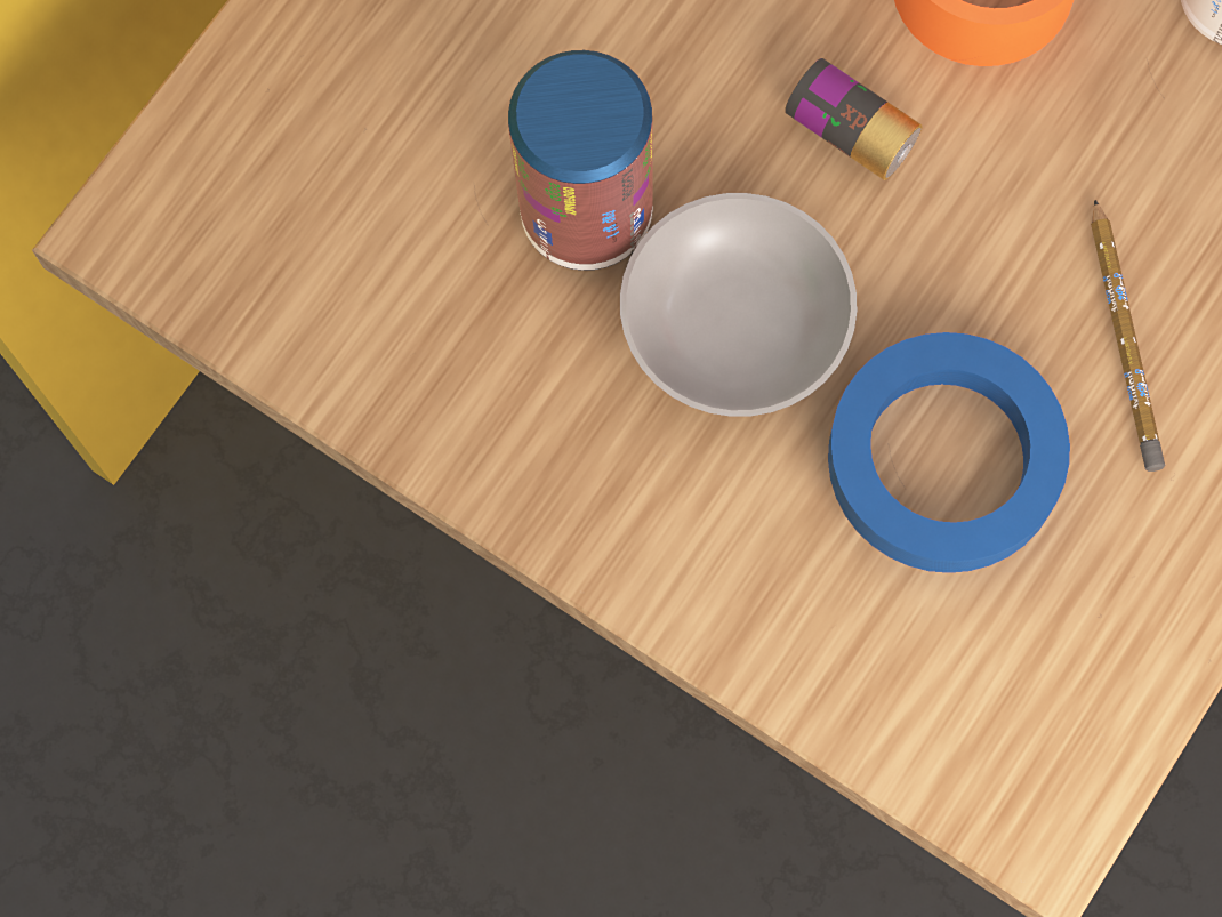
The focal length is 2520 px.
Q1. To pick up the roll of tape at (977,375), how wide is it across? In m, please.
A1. 0.113 meters

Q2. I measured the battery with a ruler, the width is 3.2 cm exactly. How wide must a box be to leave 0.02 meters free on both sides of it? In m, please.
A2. 0.072 meters

